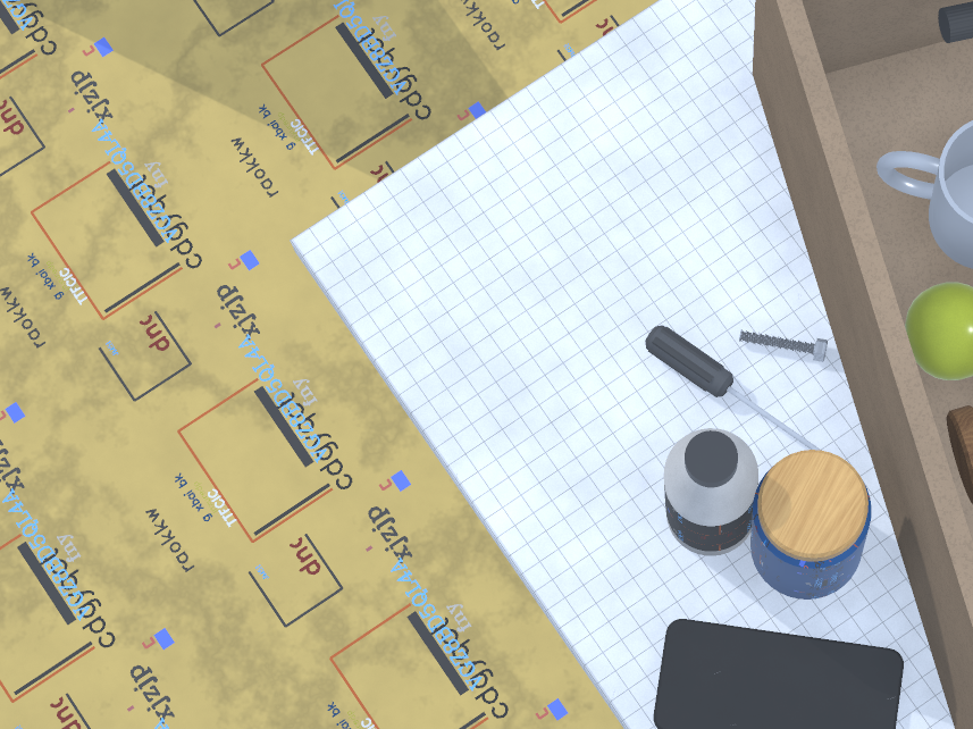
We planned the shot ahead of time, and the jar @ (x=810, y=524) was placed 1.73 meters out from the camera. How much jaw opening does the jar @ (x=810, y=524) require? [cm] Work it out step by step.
Distance from the camera ≈ 173.0 cm (from the question)
Endpoints: (753, 510), (865, 538)
Apparent size = sqrt((865 - 753)^2 + (538 - 510)^2) = 115 px
Focal length ≈ 3050 px
True size = distance from the camera * apparent size / focal length = 173.0 * 115 / 3050 = 6.5 cm
